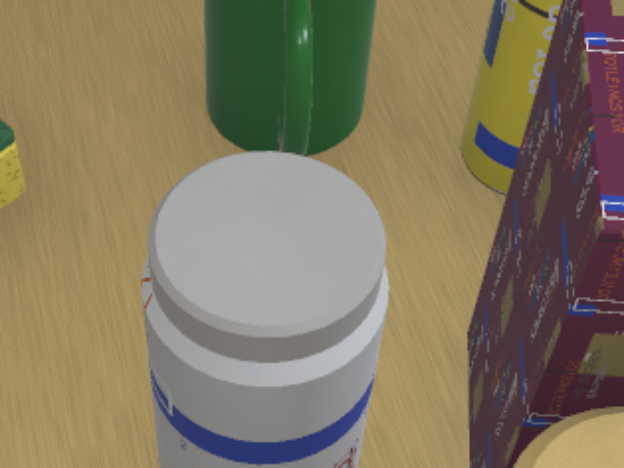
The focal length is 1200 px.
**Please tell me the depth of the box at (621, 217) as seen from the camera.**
267 mm.

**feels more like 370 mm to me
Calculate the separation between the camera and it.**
267 mm.

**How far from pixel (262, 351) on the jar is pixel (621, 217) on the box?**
87 mm.

